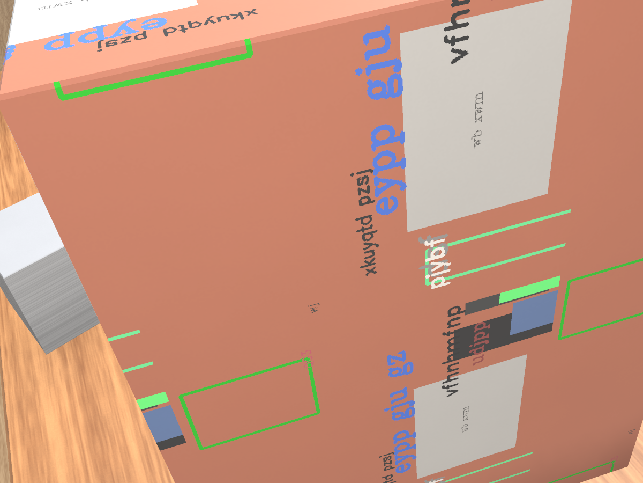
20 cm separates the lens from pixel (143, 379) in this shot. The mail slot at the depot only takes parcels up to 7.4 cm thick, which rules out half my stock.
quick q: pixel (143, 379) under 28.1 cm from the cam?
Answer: Yes.
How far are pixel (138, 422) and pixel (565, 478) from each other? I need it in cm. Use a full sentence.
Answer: A straight line from pixel (138, 422) to pixel (565, 478) would be 21.9 cm long.
